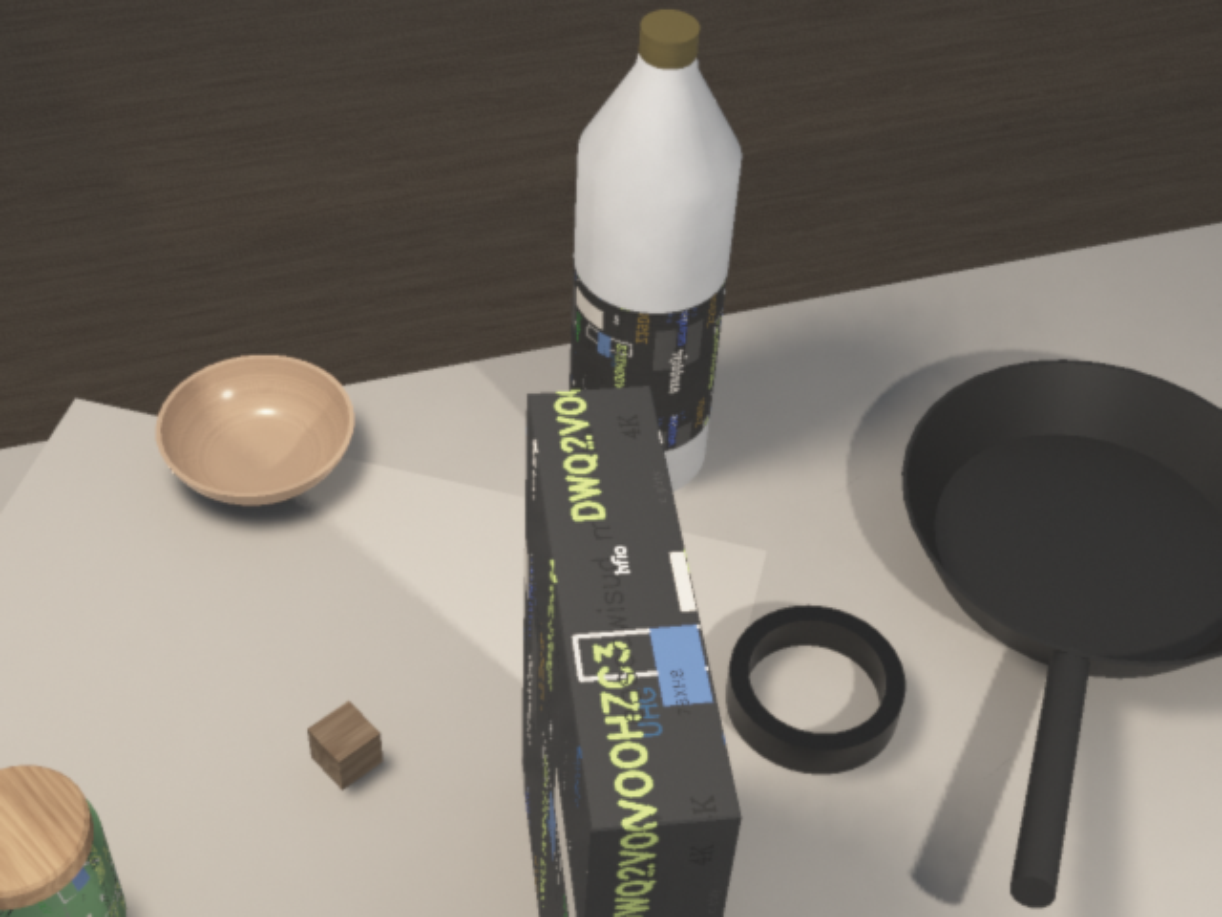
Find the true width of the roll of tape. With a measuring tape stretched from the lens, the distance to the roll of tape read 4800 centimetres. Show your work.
4800 centimetres can't be right, so I'll go by the picture.
Distance ≈ 97.5 cm
Edge pixels: (727, 672), (900, 707)
Apparent size = √((900 - 727)² + (707 - 672)²) = 177 px
Focal length ≈ 1780 px
Real size = distance × apparent size / focal length = 97.5 × 177 / 1780 = 9.7 cm
